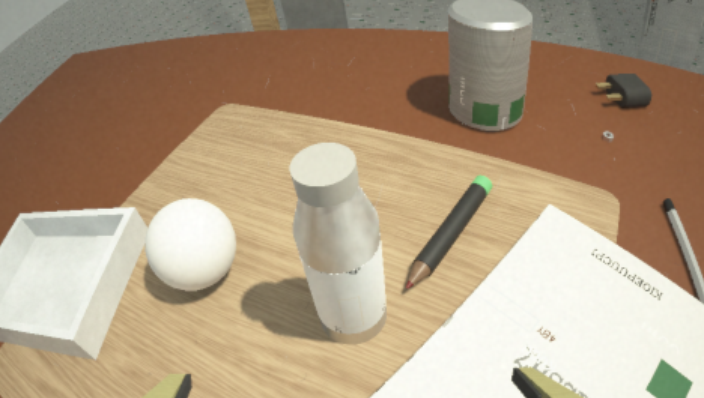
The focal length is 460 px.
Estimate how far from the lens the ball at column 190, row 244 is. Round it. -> 28 centimetres
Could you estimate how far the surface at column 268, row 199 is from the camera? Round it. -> 39 centimetres
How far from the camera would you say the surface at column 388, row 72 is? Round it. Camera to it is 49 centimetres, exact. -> 49 centimetres
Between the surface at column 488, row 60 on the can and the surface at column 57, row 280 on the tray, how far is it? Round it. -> 40 centimetres
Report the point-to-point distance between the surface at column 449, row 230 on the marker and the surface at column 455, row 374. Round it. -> 11 centimetres
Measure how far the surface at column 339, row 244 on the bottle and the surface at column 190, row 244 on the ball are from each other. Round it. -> 11 centimetres
